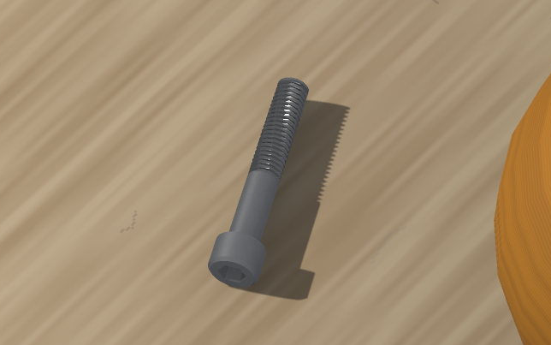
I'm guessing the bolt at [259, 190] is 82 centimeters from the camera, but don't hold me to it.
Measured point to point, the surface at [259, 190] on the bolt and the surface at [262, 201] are 0.2 centimeters apart.
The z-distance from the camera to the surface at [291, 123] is 73.2 centimeters.
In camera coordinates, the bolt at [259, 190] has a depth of 72.2 centimeters.
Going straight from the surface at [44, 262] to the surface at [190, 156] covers 3.4 centimeters.
